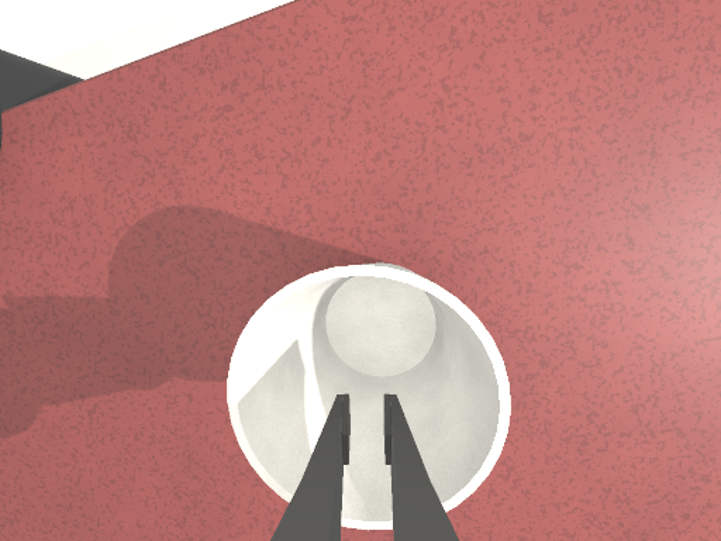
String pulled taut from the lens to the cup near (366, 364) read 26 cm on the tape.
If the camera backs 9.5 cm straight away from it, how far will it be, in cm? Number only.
35.5
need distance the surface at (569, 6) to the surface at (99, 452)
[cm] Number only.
40.6
